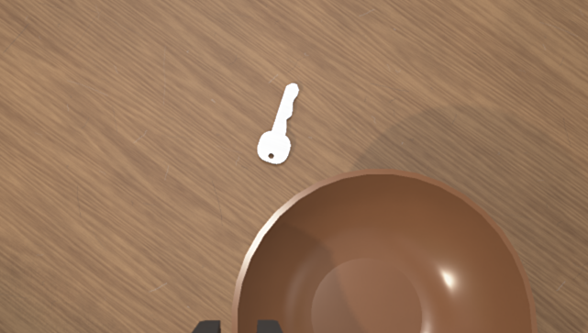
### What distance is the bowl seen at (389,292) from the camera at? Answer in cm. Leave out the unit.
33.5

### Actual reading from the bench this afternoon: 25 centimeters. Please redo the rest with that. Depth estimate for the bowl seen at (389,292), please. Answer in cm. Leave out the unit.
25

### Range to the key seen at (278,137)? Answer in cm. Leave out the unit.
25.9

